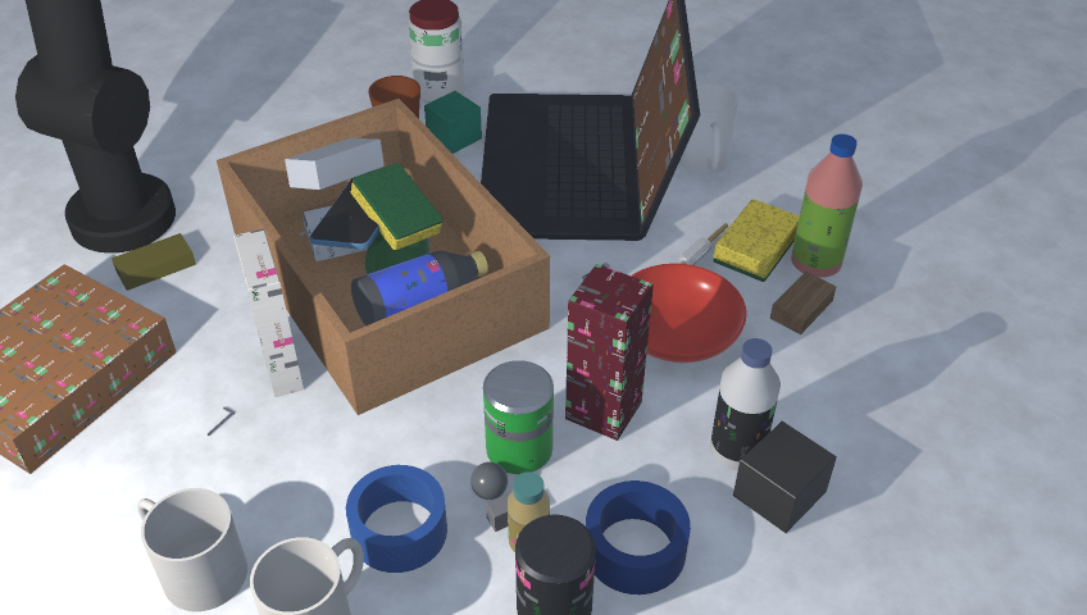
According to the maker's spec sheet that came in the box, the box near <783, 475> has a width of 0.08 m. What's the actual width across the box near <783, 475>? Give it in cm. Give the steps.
True size = 8.0 cm (given)
There's nothing to calculate: the width is 8.0 cm.
